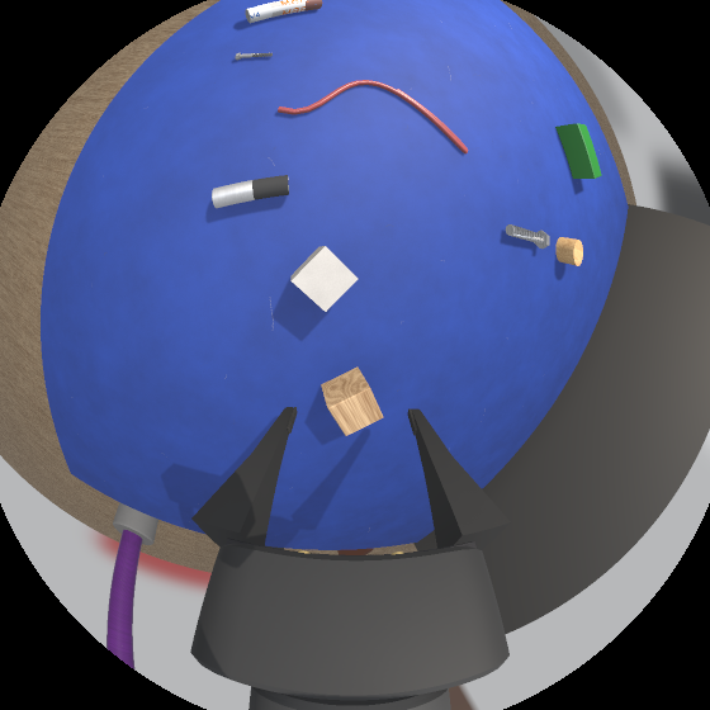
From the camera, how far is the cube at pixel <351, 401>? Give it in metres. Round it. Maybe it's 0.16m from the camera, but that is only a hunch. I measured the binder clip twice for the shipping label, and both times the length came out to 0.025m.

0.17m

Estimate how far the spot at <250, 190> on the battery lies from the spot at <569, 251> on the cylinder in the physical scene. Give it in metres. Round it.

0.34m

